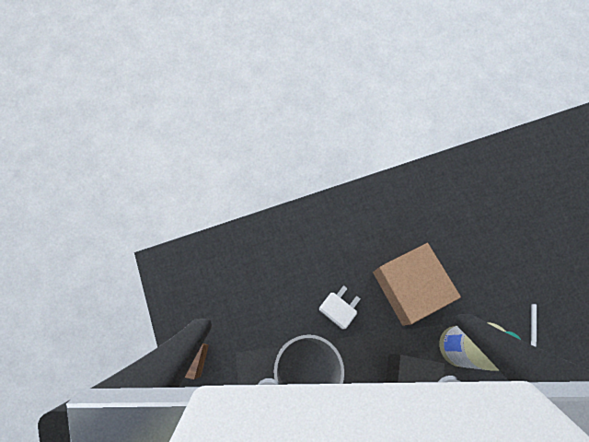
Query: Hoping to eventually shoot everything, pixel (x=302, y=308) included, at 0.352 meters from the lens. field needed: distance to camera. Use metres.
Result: 0.521
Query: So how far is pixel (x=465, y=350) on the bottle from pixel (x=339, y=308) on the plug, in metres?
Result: 0.156
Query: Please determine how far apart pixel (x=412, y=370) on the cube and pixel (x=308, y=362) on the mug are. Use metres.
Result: 0.129
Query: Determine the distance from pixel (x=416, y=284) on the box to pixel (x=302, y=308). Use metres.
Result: 0.153
